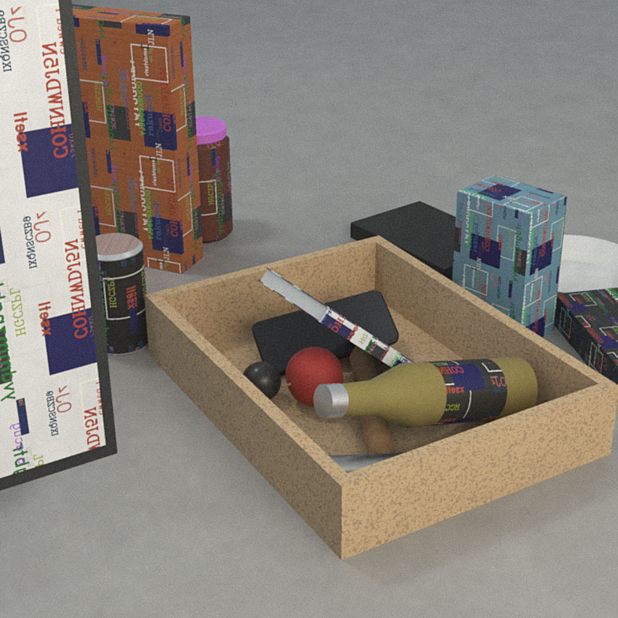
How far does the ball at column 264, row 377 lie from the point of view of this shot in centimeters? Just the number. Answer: 114.9
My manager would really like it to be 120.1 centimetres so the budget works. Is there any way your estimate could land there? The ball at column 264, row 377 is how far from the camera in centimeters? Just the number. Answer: 114.9
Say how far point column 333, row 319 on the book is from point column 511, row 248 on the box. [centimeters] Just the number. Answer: 26.7
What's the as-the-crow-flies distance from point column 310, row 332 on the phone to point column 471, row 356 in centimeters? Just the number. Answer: 17.4
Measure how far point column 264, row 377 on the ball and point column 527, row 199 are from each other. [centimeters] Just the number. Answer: 34
